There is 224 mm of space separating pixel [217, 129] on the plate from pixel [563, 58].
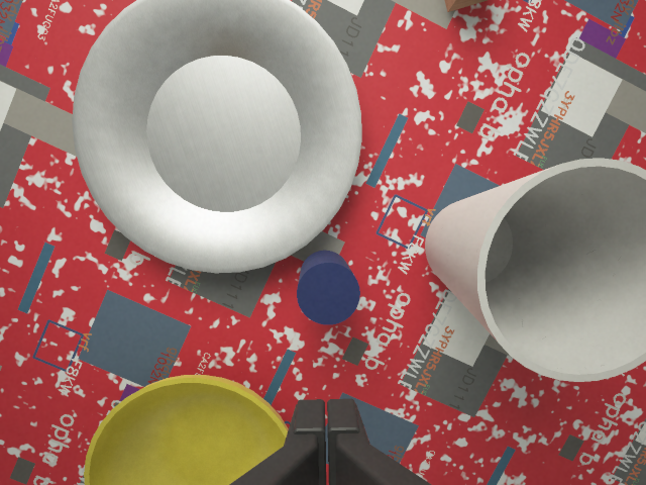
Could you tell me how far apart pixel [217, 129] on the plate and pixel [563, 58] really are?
224 mm
